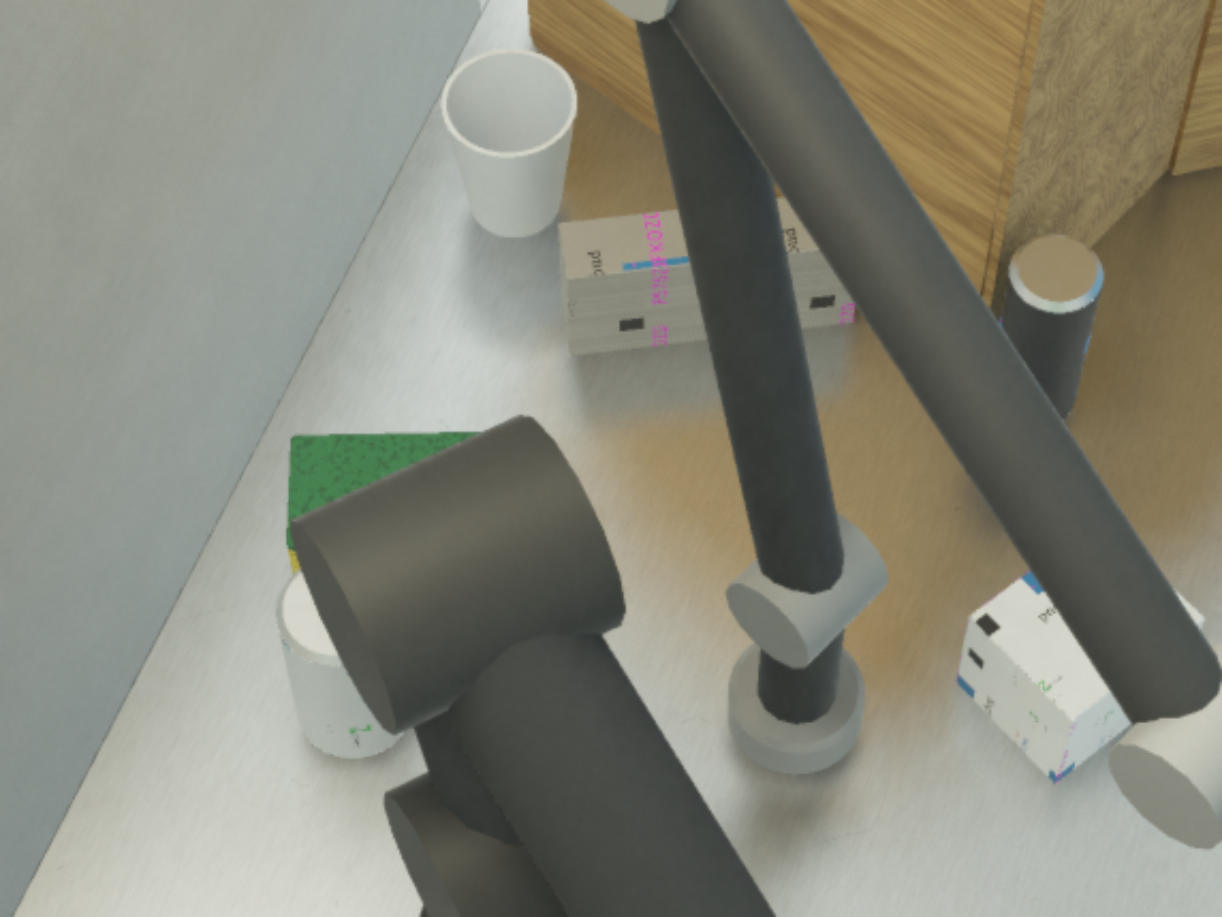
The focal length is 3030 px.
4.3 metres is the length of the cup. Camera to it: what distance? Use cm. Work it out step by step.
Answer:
4.3 metres can't be right, so I'll go by the picture.
True span ≈ 11.5 cm
Endpoints: (509, 50), (509, 236)
Span in the image = 236 - 50 = 186 px
Distance from the camera = focal length · true span / span in the image = 3030 · 11.5 / 186 = 187.3 cm
